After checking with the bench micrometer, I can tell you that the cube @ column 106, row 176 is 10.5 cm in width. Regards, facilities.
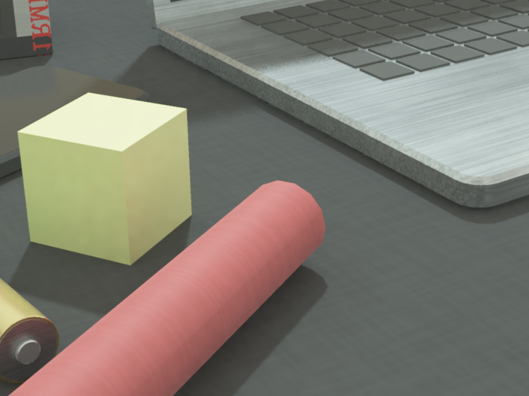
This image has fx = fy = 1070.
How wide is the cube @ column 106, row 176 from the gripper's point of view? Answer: 10.5 cm wide.
